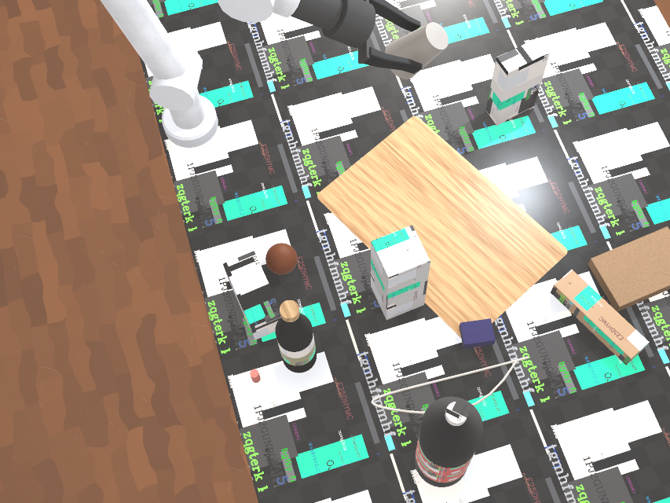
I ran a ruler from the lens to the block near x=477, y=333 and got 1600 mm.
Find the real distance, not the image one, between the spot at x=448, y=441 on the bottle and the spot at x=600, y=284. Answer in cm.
I get 51 cm.
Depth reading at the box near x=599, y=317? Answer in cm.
159 cm.
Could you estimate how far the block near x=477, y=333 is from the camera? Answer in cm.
160 cm from the camera.
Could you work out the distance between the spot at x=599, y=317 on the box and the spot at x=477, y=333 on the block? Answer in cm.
Straight line: 21 cm.
